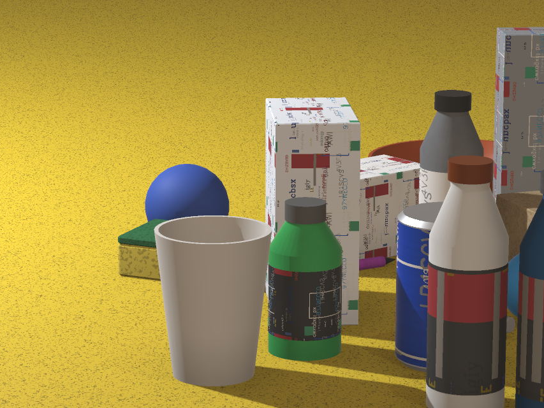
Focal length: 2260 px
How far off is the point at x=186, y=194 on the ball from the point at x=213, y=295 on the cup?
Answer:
Looks like 0.36 m.
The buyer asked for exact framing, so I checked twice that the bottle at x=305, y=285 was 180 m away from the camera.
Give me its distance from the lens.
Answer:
That 180 m doesn't fit this picture. I'd estimate 1.62 m.
